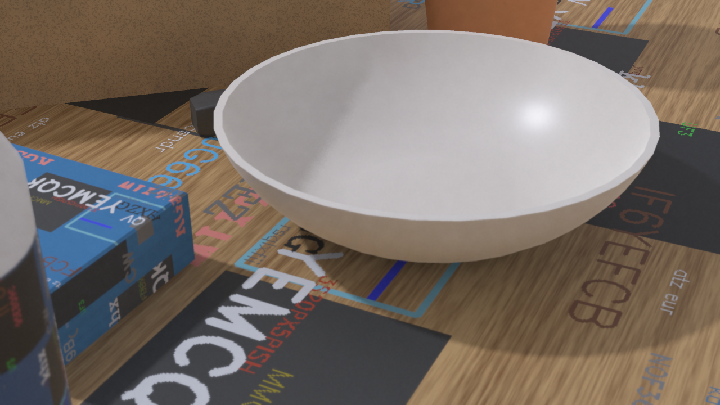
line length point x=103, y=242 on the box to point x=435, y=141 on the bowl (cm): 15.4
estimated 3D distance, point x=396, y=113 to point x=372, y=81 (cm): 1.7
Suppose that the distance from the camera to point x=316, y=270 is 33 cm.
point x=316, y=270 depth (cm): 33
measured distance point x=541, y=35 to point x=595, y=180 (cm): 14.4
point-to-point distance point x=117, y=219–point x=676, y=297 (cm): 17.7
